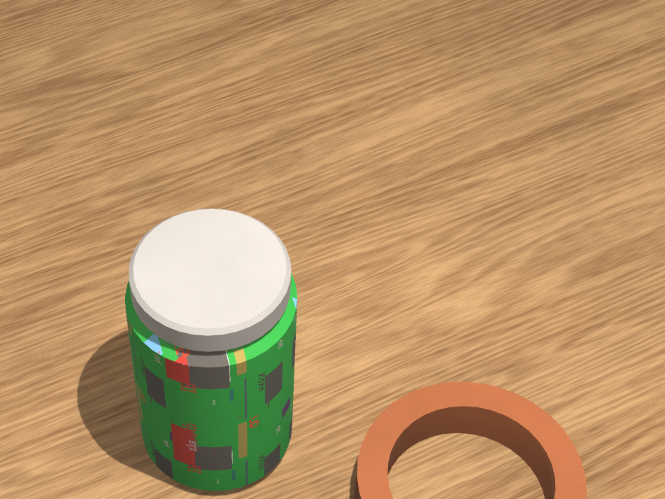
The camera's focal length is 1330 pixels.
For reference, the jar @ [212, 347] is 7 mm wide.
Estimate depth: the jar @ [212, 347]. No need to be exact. 53 cm.
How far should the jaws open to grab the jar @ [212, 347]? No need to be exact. I think there's been a mix-up: it looks like 7 cm, not 7 mm.
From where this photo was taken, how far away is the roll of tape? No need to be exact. 63 cm.
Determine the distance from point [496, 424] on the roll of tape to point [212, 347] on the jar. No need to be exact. 17 cm.
